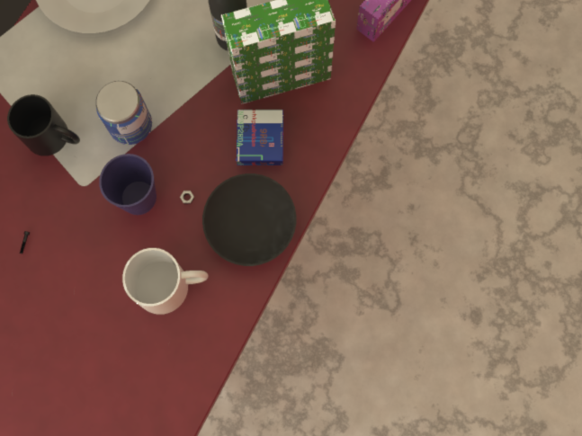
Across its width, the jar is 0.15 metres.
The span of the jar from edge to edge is 0.15 metres.
